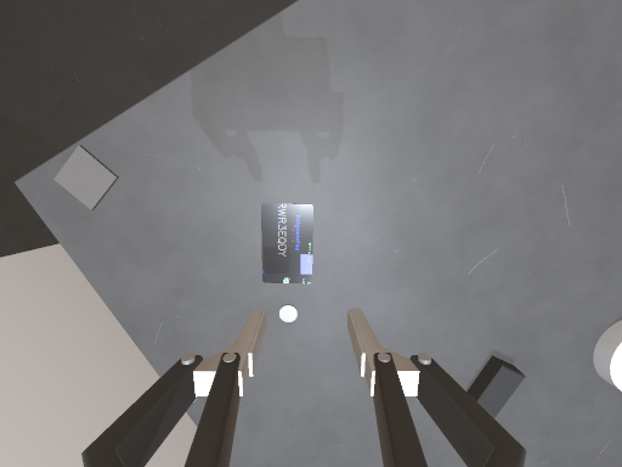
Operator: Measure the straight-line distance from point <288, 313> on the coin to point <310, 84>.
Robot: The distance is about 234 mm.
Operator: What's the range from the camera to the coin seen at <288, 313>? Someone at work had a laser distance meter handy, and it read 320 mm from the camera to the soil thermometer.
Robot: About 285 mm from the camera.
